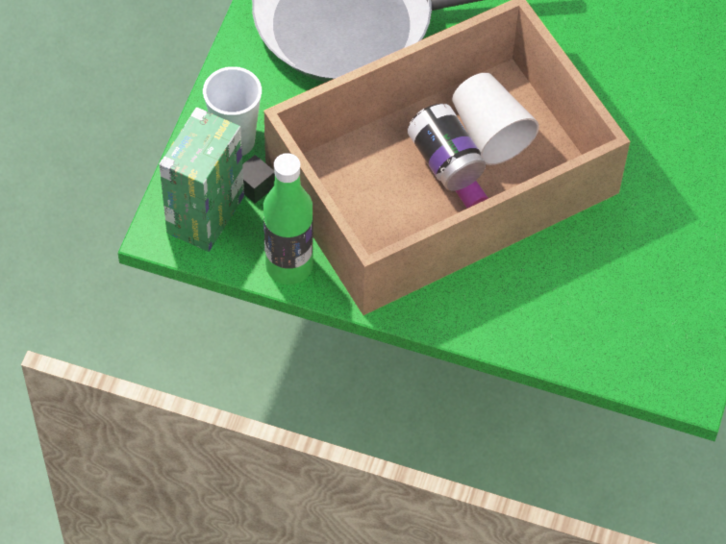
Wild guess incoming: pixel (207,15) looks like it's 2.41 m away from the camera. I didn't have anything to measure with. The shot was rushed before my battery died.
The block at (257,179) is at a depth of 2.87 m.
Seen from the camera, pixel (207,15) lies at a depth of 4 m.
